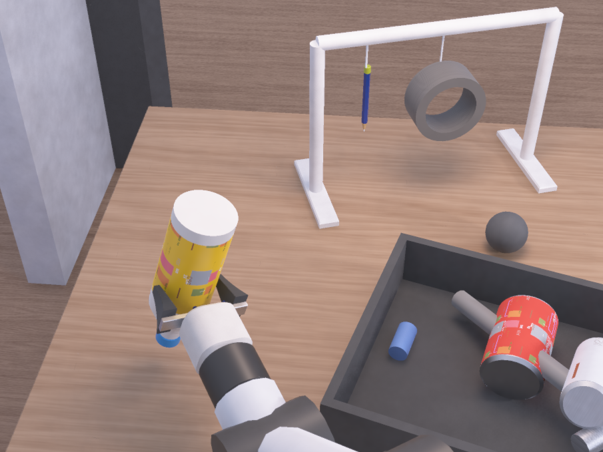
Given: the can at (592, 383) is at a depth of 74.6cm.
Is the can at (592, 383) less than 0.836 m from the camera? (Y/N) Y
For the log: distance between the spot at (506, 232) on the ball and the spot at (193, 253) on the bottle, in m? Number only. 0.418
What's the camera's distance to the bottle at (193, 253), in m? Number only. 0.767
